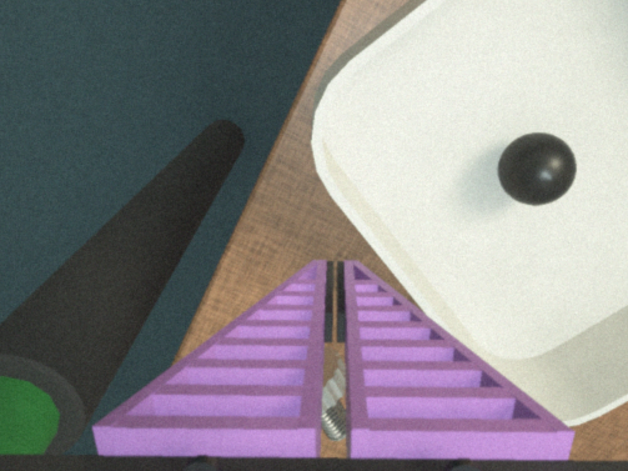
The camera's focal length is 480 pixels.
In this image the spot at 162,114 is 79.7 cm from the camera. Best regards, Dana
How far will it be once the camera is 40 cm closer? 39.7 cm
